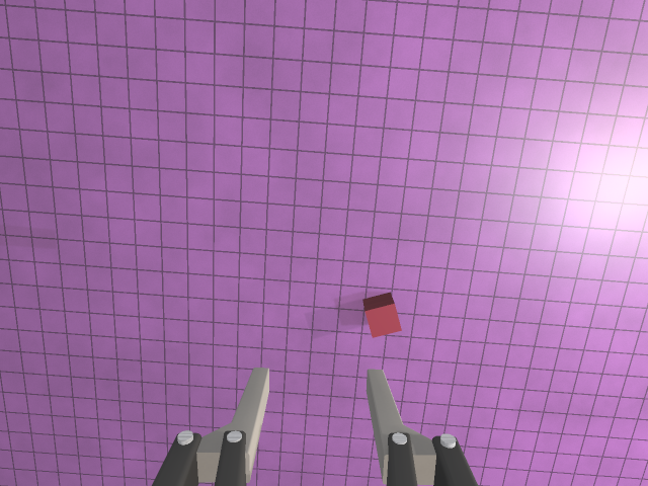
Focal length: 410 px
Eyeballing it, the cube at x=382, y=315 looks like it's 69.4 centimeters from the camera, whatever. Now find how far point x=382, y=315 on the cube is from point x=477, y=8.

23.2 centimeters

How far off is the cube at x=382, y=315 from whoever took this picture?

The camera is 32.3 centimeters from the cube at x=382, y=315.

